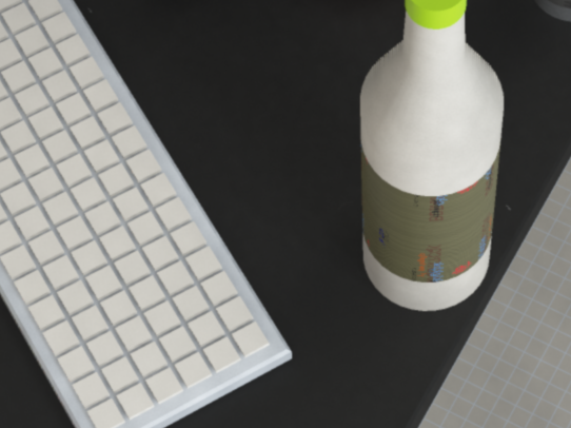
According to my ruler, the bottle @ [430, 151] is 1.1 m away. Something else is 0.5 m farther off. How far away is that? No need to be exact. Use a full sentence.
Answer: That would be 1.6 m.
